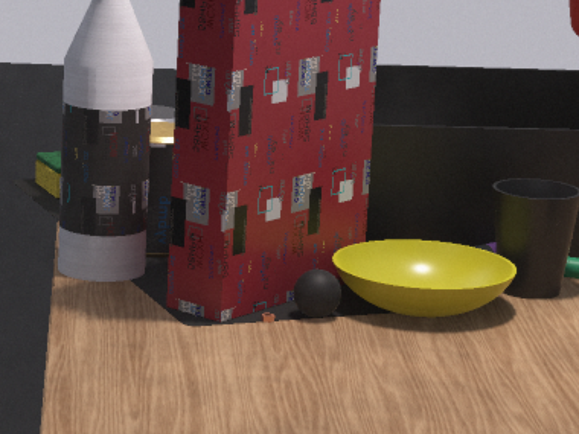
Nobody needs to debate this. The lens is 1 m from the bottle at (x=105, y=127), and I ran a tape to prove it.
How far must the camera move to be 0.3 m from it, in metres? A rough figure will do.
0.7 m
